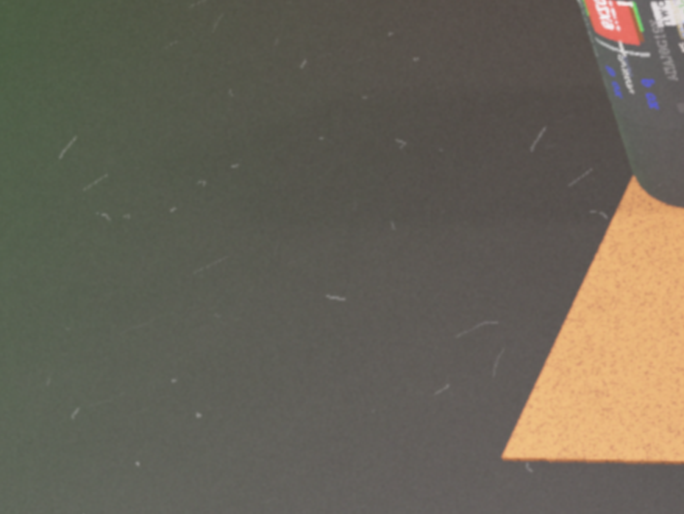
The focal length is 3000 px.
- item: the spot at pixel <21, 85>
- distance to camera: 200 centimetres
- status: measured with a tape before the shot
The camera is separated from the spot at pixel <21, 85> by 200 centimetres.
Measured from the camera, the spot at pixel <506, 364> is 160 centimetres away.
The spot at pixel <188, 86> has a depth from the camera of 193 centimetres.
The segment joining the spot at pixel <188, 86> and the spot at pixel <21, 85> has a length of 13 centimetres.
